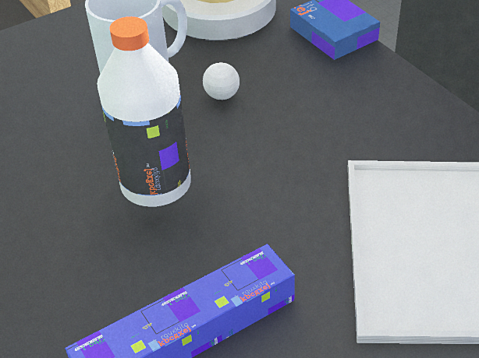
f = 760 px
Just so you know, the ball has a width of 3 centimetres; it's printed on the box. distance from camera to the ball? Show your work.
Actual size = 3.0 cm (from the question)
Edge pixels: (203, 81), (239, 81)
Size in the image = 239 - 203 = 36 px
Distance = focal length × actual size / size in the image = 760 × 3.0 / 36 = 63.3 cm
